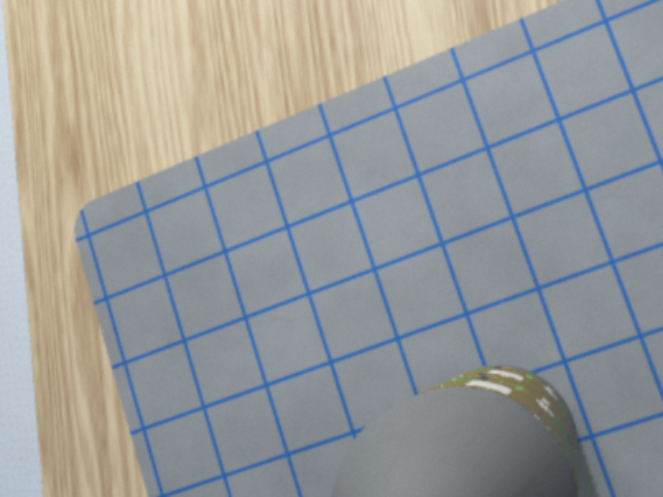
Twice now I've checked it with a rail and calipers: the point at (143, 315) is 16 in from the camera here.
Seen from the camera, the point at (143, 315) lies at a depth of 16 in.
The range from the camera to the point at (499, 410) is 7.7 in.
